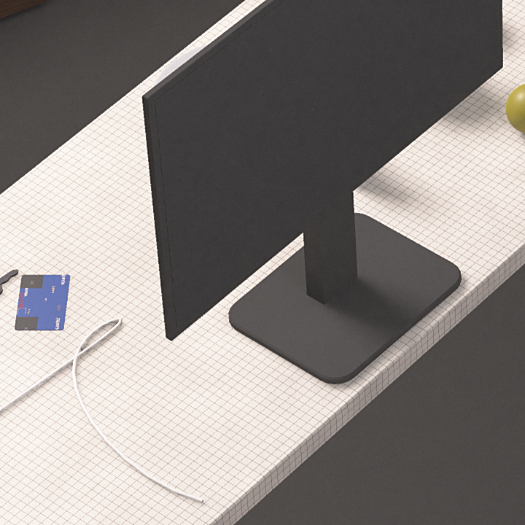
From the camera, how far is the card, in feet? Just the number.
13.3
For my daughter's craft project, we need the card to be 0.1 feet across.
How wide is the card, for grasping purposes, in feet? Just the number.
0.2
